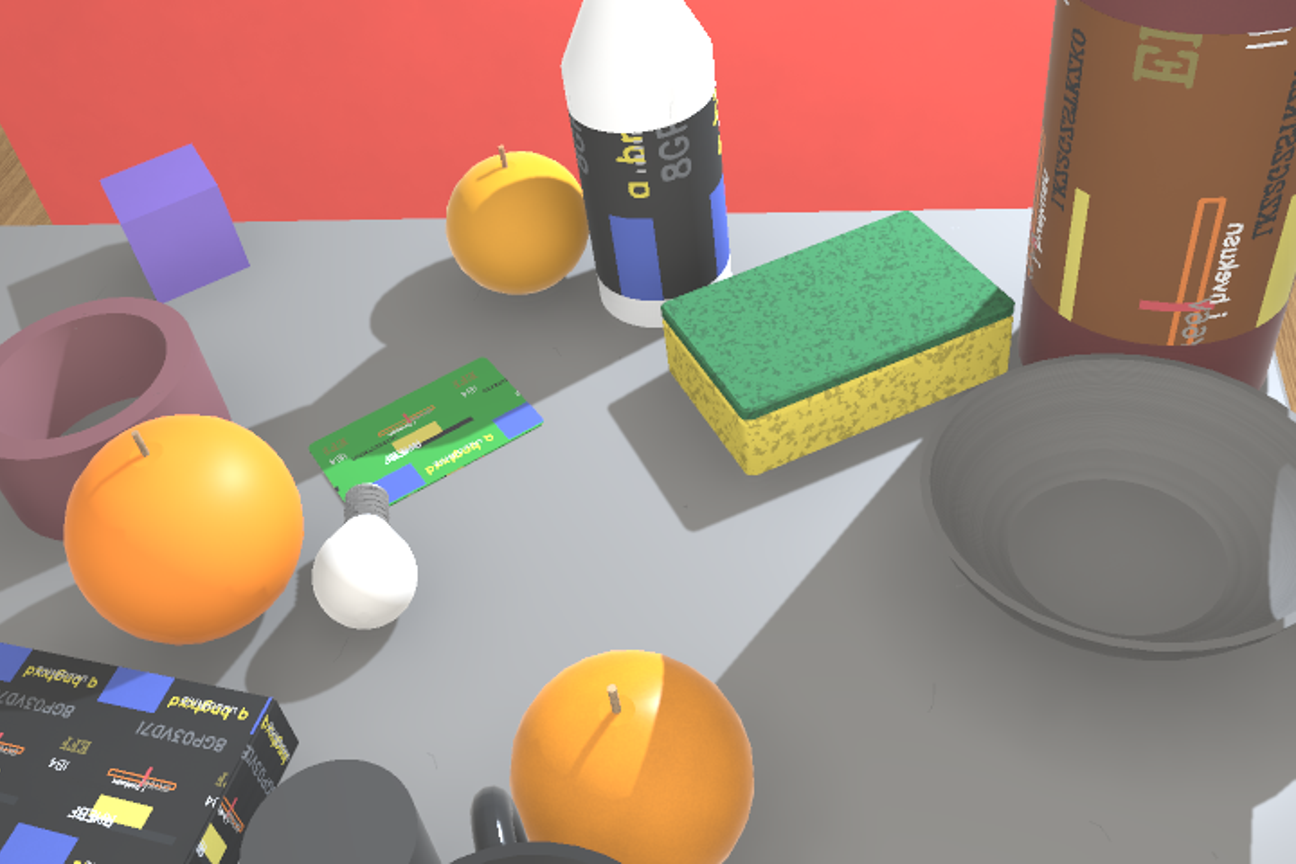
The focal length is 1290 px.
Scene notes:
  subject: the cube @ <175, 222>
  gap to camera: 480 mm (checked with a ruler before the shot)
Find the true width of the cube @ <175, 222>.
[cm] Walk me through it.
Distance from the camera = 48.0 cm, as given
Edges: (129, 242), (224, 202)
Span in pixels = √((224 - 129)² + (242 - 202)²) = 103 px
Physical span = distance from the camera × span in pixels / focal length = 48.0 × 103 / 1290 = 3.8 cm
